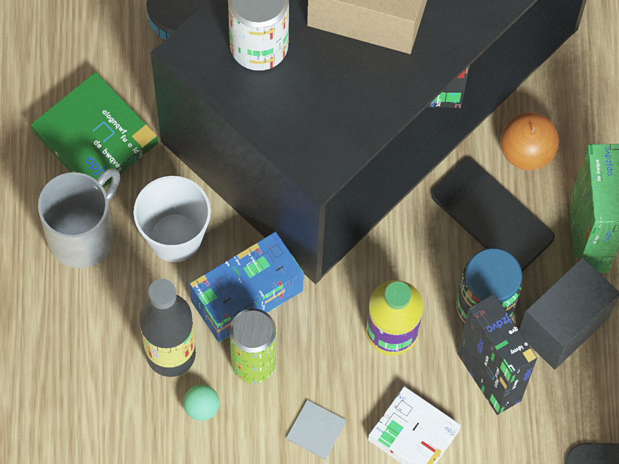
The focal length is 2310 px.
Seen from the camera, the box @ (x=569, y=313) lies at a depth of 2.69 m.
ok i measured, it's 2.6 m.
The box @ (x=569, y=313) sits 2.6 m from the camera.
